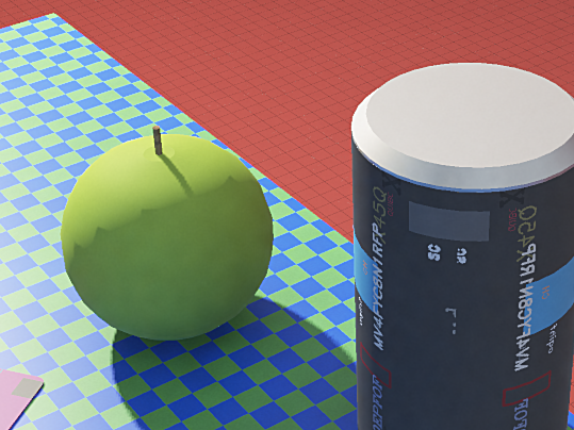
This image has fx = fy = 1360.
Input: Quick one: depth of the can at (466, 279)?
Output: about 363 millimeters
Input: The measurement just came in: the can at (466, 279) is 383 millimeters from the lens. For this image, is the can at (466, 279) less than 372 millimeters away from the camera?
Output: no
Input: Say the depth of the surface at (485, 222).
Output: about 372 millimeters
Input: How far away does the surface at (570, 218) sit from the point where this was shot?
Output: about 385 millimeters
